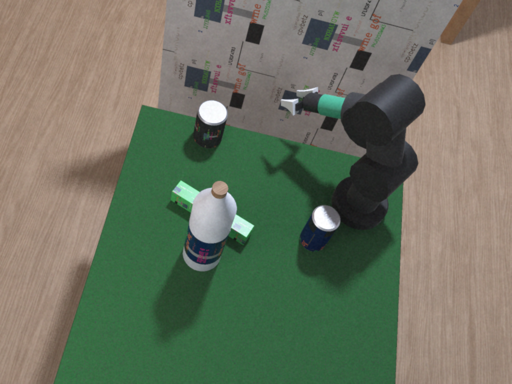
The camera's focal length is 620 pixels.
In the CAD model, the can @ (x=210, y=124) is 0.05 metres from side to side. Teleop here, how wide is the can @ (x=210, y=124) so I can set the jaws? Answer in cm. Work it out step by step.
Actual size ≈ 5.0 cm (given)
So the width is 5.0 cm.
